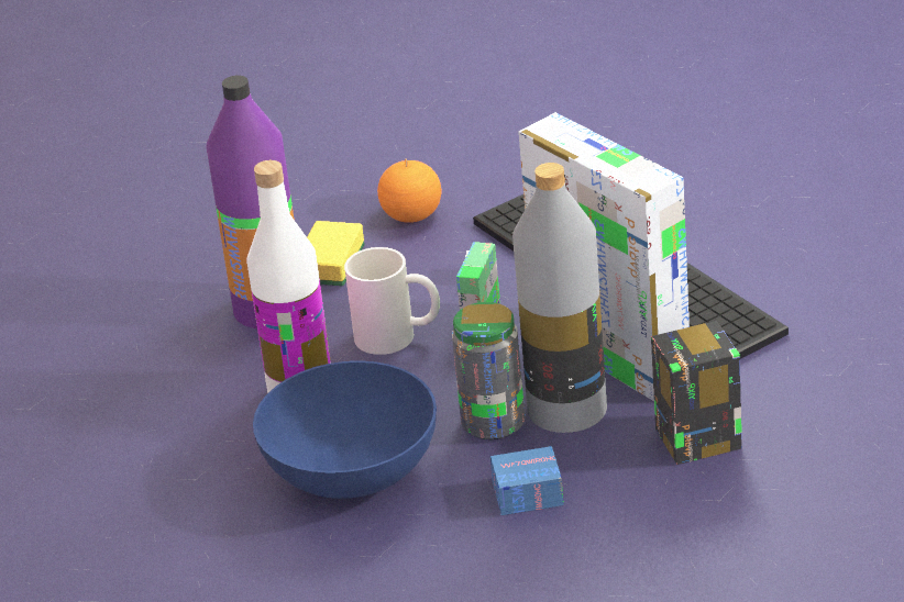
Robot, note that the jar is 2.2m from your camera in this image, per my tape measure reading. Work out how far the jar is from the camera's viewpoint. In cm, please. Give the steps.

Distance from the camera = 220.0 cm, as given
Answer: 220.0 cm
